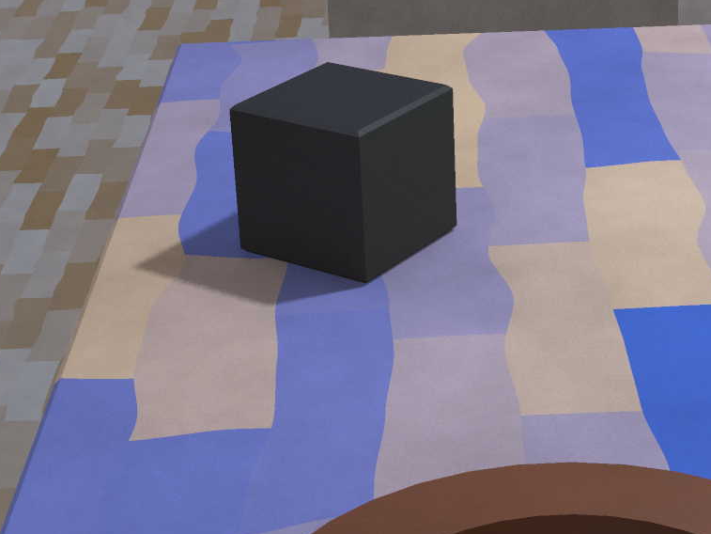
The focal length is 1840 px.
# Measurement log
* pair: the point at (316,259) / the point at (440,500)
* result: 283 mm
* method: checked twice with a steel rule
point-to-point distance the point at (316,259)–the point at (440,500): 283 mm
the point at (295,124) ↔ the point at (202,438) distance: 146 mm
